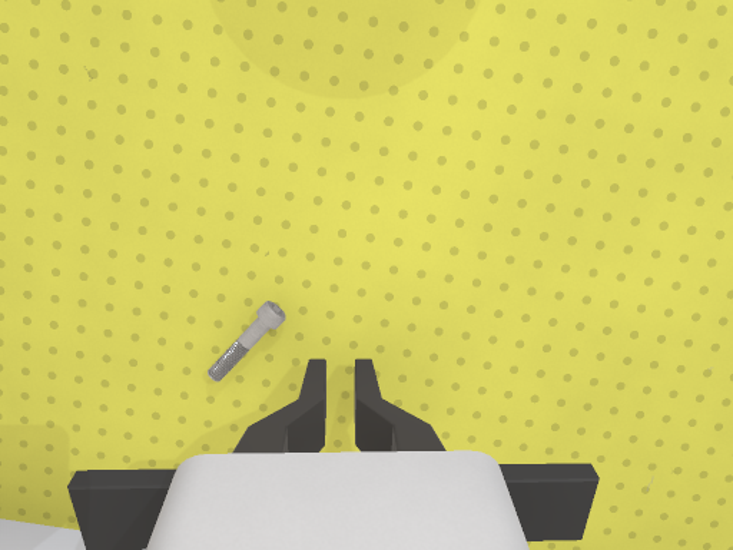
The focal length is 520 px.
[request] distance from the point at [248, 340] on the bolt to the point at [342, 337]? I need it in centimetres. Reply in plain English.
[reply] It comes to 3.3 centimeters.
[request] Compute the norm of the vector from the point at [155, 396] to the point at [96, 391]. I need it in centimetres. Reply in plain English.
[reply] 2.2 centimeters or so.
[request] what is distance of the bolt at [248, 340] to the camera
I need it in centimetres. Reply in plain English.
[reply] Roughly 18 centimeters.
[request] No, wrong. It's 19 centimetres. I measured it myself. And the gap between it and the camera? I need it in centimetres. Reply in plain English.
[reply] From what you told me, 19 centimeters.
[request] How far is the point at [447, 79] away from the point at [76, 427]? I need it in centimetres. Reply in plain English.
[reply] I get 19.3 centimeters.
